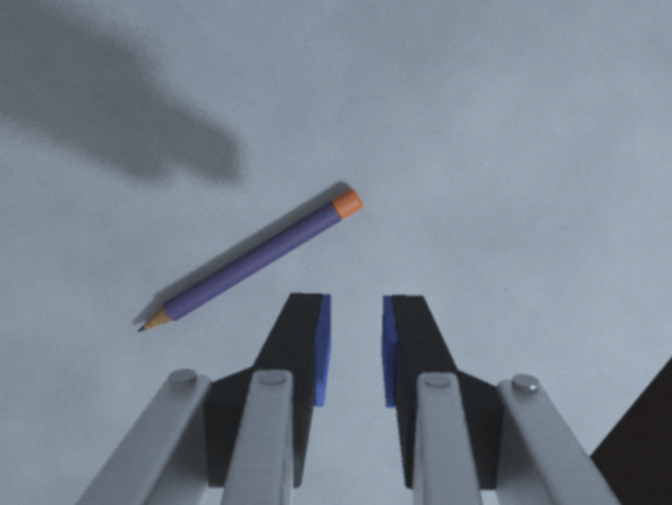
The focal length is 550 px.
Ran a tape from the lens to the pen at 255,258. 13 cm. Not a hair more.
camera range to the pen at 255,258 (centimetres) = 13
